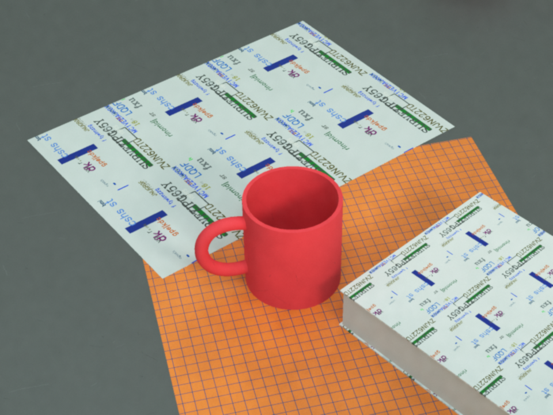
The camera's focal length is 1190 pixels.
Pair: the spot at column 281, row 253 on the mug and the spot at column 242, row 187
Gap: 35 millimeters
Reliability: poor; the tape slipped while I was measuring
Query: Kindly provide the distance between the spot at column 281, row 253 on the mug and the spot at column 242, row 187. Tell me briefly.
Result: About 150 millimeters.
